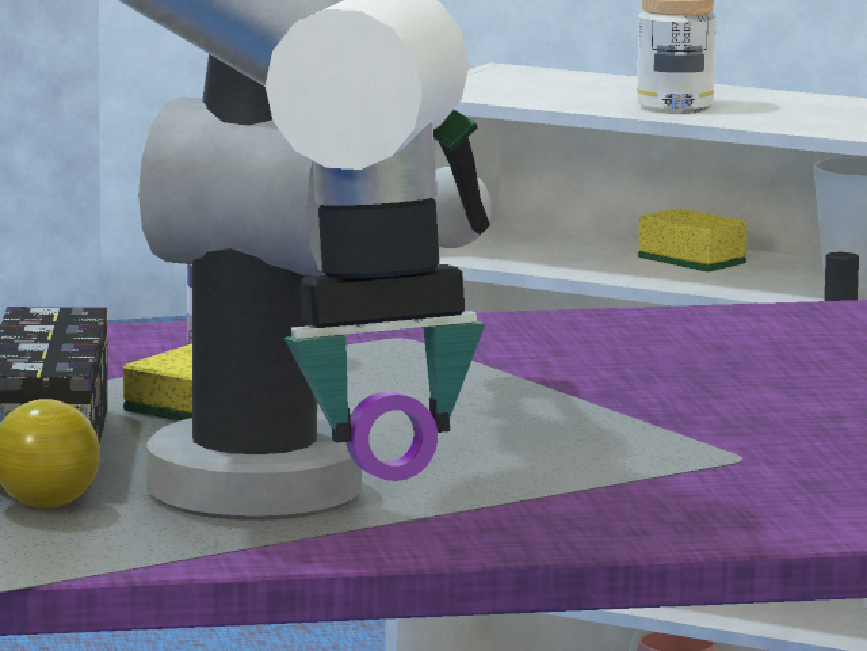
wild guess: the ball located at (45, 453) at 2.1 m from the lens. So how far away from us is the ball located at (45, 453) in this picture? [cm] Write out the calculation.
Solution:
Real span ≈ 6.5 cm
Endpoints: (7, 491), (83, 415)
Span in the image = √((83 − 7)² + (491 − 415)²) = 107 px
Focal length ≈ 3970 px
Distance = focal length × real span ÷ span in the image = 3970 × 6.5 ÷ 107 = 241.2 cm
